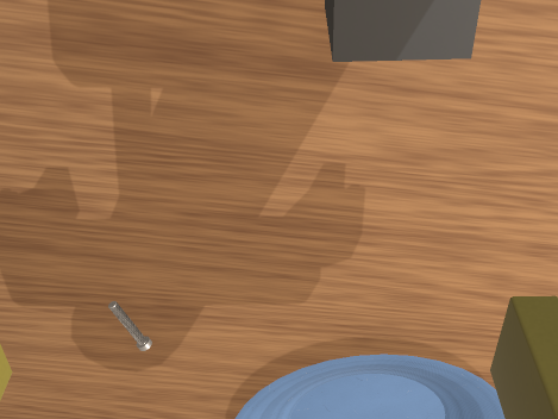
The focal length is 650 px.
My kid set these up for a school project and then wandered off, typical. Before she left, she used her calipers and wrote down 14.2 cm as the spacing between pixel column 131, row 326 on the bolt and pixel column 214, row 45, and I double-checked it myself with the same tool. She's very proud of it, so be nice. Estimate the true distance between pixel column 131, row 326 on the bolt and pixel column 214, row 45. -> 14.2 cm
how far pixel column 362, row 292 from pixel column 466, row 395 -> I get 8.3 cm.
